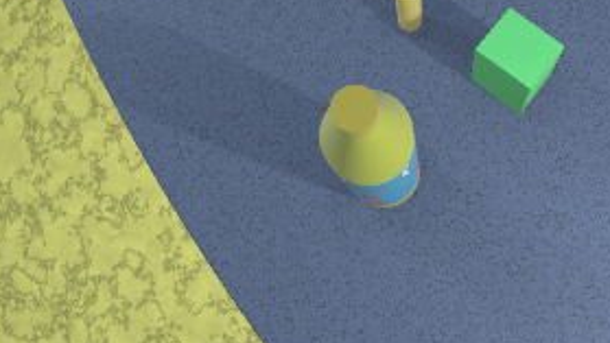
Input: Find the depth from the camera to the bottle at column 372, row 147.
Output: 0.388 m.
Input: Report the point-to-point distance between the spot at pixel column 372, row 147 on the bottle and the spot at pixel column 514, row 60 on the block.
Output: 0.174 m.
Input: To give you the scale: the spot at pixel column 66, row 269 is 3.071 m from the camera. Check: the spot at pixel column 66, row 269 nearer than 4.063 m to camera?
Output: Yes.
